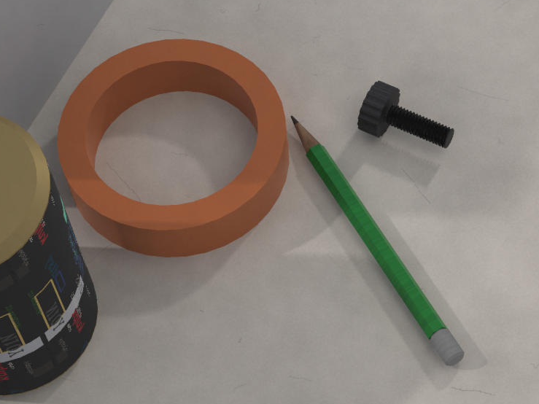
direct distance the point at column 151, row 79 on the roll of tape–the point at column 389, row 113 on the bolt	0.111 meters
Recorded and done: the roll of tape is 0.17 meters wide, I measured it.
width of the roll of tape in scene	0.17 meters
